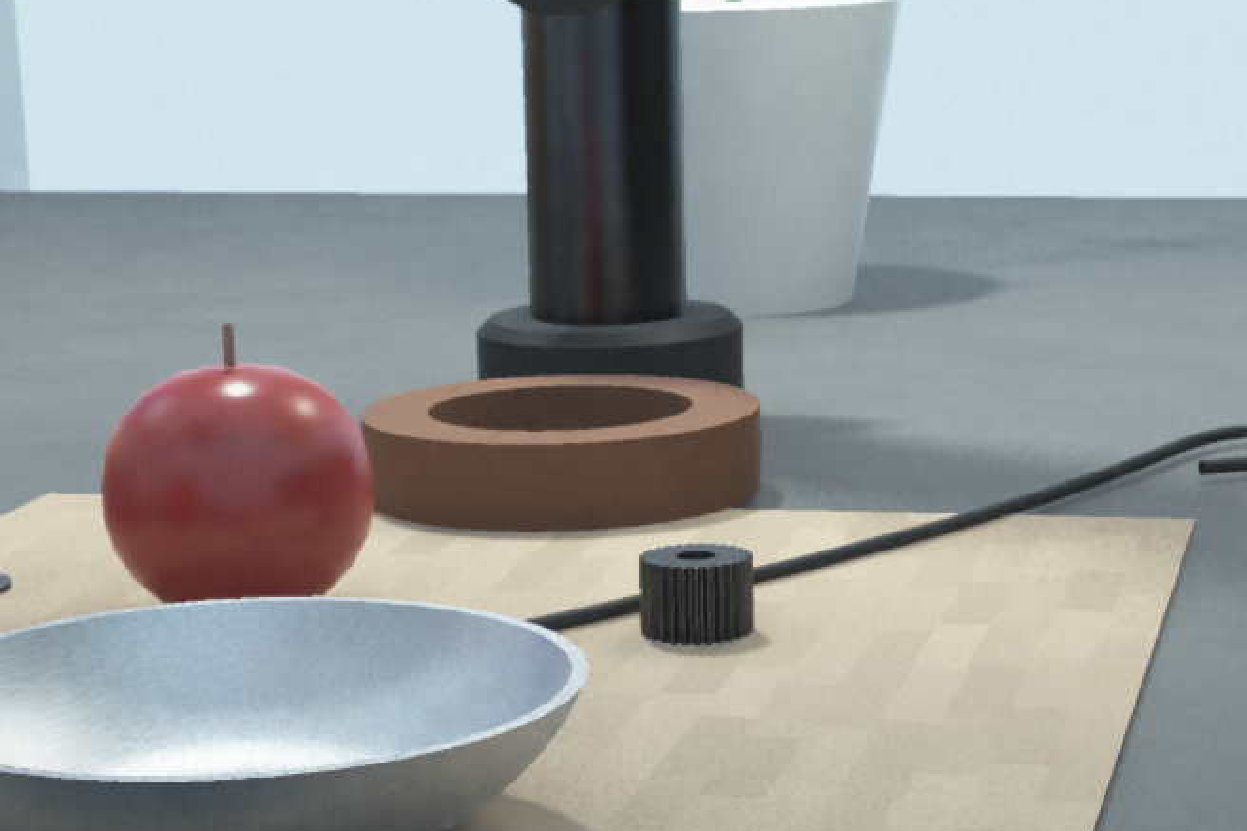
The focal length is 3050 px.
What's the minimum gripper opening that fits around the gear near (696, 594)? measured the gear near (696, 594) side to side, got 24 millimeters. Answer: 24 millimeters
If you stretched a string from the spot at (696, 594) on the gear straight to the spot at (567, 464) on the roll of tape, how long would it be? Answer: 123 millimeters
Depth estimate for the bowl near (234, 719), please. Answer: 570 millimeters
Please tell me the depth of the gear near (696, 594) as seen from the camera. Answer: 647 millimeters
